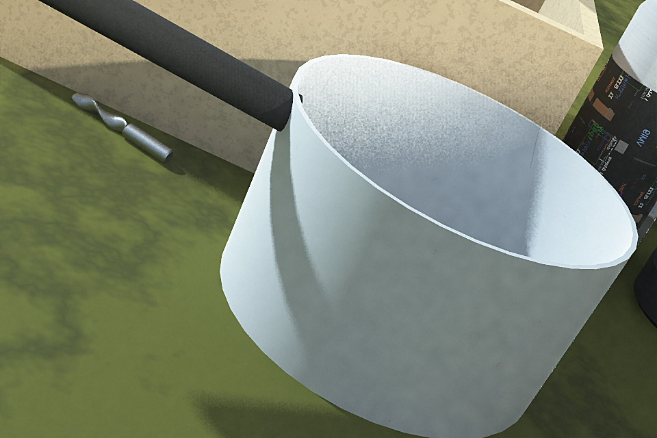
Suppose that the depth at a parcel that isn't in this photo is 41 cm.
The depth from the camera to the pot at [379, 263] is 53 cm.
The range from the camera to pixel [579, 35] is 68 cm.
